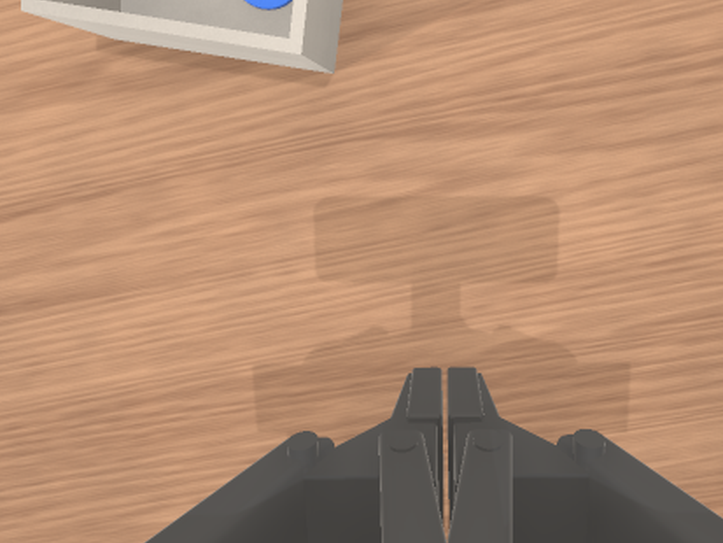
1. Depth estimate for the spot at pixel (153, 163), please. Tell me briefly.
18.8 cm from the camera.
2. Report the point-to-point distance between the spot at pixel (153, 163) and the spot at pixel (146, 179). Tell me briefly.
Roughly 0.7 cm.
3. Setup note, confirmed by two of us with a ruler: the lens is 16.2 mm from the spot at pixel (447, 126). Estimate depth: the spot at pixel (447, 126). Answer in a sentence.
16.2 mm can't be right. It looks like about 16.2 cm.
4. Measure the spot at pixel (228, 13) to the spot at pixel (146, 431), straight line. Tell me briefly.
17 cm or so.
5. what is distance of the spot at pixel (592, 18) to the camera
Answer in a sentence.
The spot at pixel (592, 18) sits about 14.2 cm away.
